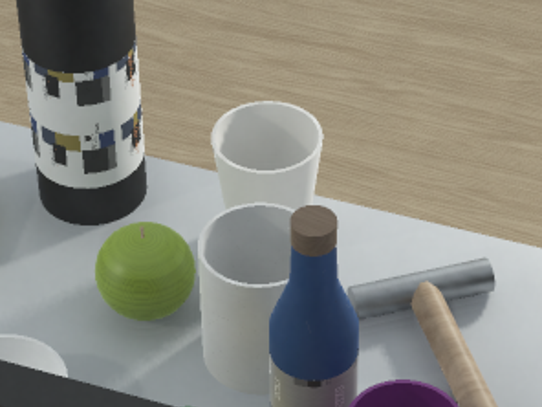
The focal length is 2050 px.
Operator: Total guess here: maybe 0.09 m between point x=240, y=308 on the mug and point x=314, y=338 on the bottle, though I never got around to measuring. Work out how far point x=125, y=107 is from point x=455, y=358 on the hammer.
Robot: 0.32 m
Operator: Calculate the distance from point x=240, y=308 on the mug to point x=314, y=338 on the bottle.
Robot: 0.12 m
